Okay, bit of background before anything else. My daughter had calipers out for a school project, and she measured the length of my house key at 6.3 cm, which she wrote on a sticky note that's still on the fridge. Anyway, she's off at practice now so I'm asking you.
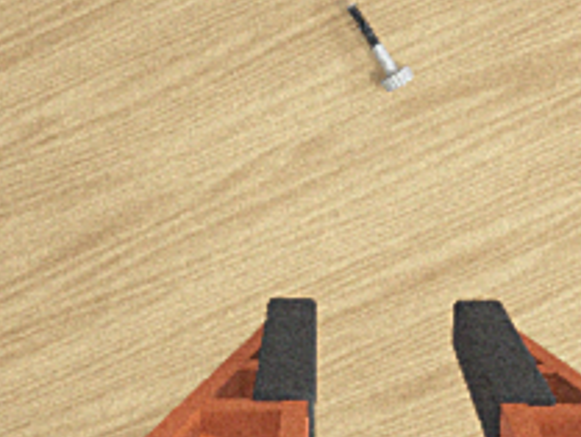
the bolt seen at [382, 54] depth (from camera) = 34.6 cm.
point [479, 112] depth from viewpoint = 35.9 cm.
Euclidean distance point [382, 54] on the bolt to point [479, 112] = 4.5 cm.
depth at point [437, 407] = 38.9 cm.
